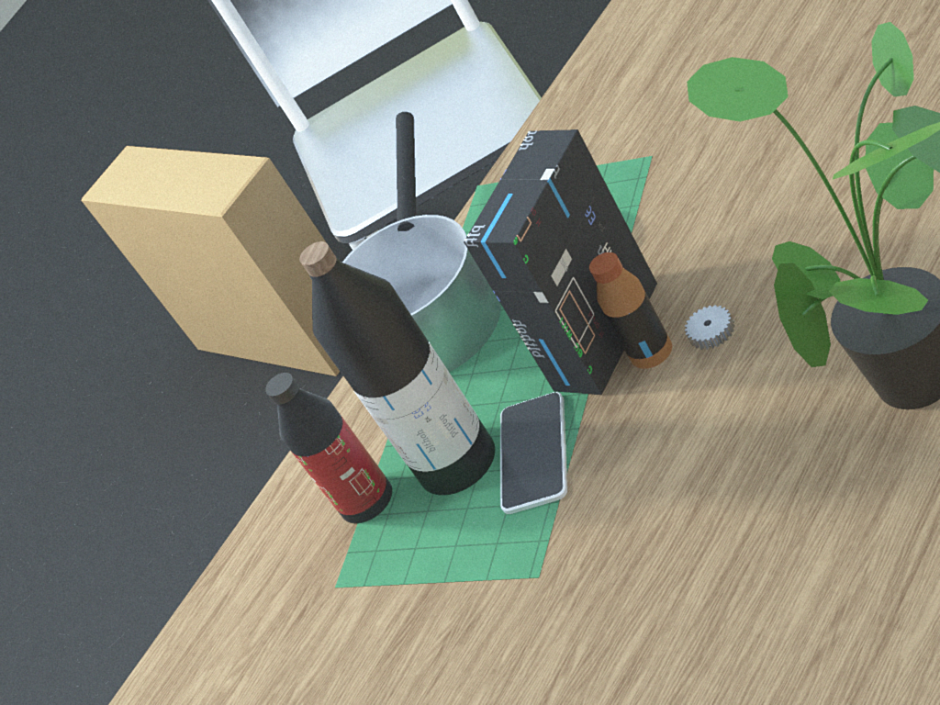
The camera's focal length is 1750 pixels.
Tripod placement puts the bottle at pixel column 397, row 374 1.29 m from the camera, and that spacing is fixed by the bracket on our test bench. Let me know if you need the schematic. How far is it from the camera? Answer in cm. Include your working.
Distance from the camera ≈ 129.0 cm (from the question)
So the depth is 129.0 cm.
